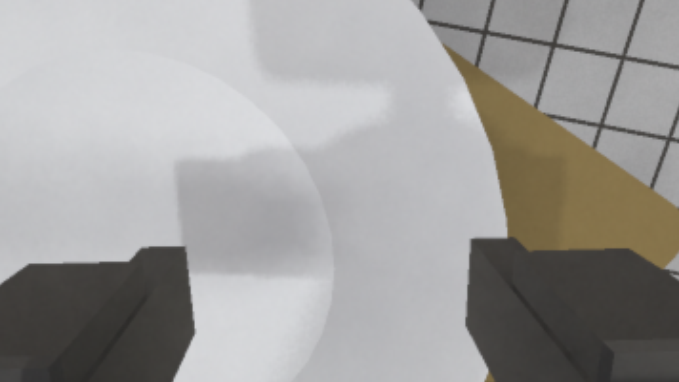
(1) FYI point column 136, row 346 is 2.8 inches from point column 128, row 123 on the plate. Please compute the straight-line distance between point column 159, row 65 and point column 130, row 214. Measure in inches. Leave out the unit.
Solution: 1.6
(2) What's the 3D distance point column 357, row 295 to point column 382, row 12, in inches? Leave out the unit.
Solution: 2.7
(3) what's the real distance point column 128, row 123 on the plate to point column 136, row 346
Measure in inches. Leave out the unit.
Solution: 2.8
